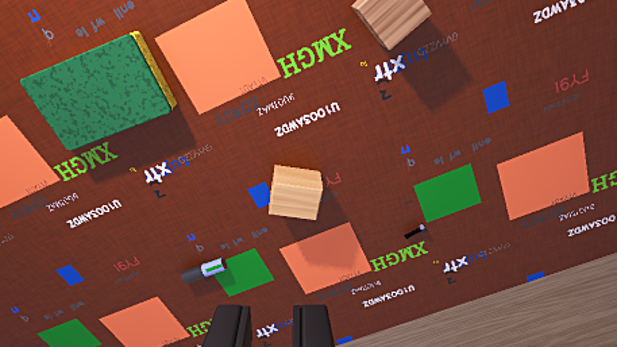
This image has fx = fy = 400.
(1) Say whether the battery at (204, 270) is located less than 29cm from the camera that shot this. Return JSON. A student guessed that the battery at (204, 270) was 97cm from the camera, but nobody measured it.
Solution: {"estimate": false}
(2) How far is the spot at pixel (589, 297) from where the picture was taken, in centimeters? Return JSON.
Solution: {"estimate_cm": 138}
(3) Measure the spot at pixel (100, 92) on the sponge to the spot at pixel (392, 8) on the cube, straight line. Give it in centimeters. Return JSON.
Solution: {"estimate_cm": 24}
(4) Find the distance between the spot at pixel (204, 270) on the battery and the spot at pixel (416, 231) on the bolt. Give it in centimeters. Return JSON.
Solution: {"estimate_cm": 23}
